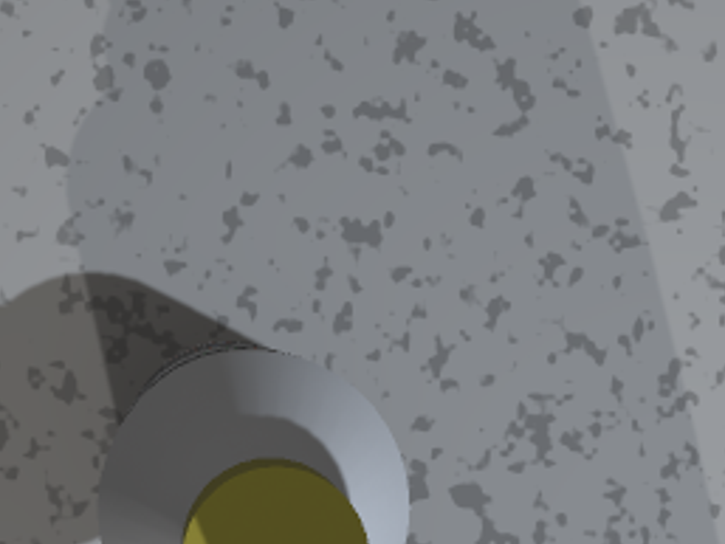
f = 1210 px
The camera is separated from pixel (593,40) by 39.8 centimetres.
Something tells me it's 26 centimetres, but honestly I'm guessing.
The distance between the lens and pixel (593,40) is 39.8 centimetres.
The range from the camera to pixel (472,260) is 38.9 centimetres.
